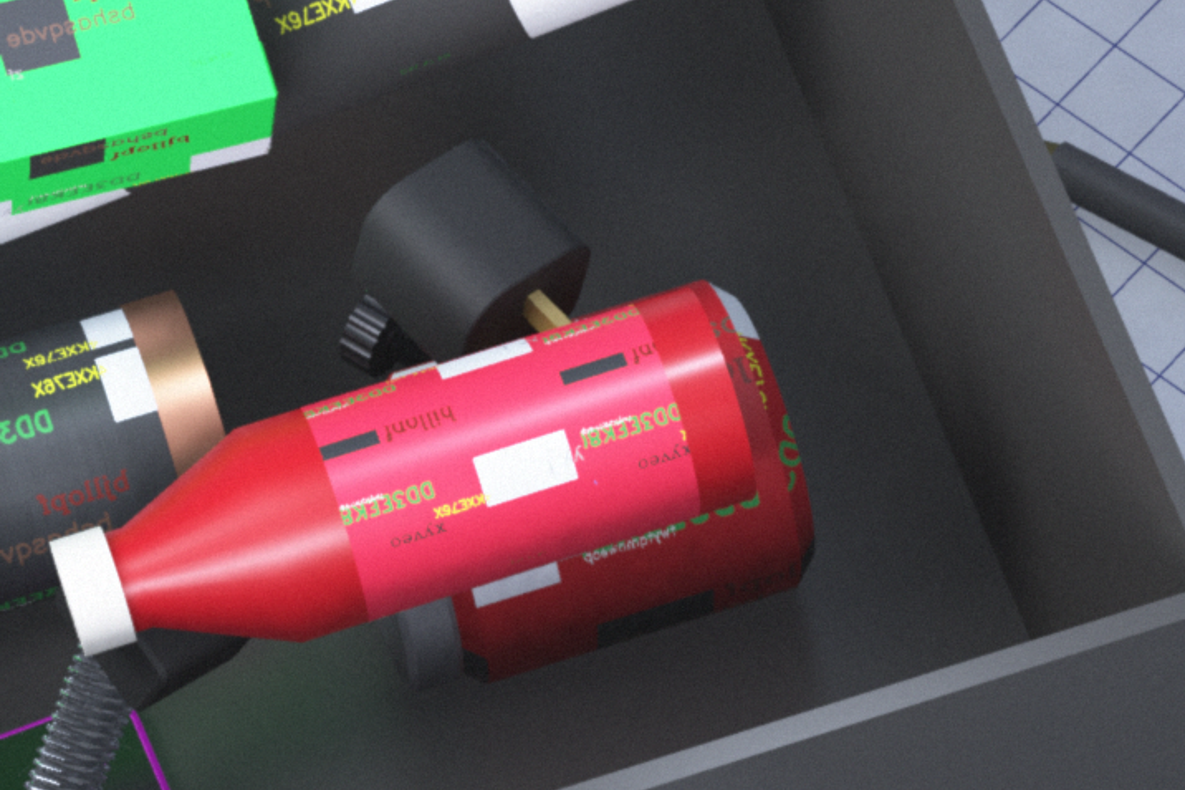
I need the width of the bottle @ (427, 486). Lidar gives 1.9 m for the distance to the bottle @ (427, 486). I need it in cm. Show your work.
Depth: about 190.0 cm, as given
Edge pixels: (367, 388), (433, 600)
Apparent size = sqrt((433 - 367)^2 + (600 - 388)^2) = 222 px
Focal length: about 6350 px
True size = depth * apparent size / focal length = 190.0 * 222 / 6350 = 6.6 cm
